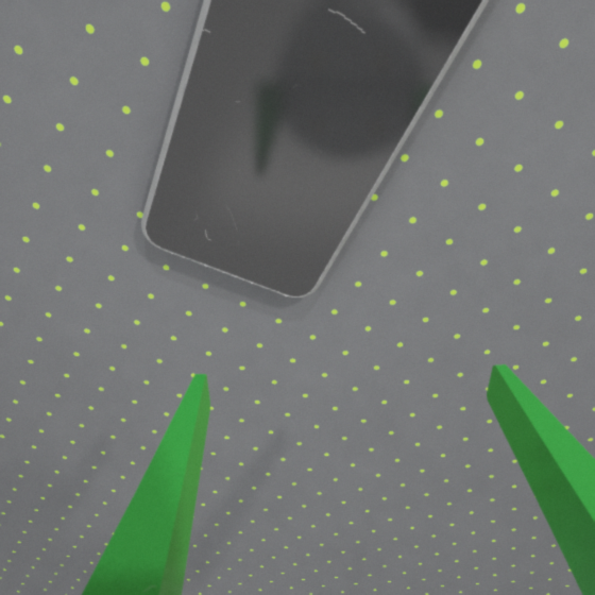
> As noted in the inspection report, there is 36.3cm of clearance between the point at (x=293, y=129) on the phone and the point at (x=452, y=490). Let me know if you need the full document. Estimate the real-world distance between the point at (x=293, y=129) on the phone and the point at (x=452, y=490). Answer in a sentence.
I'll go with the given 36.3cm.
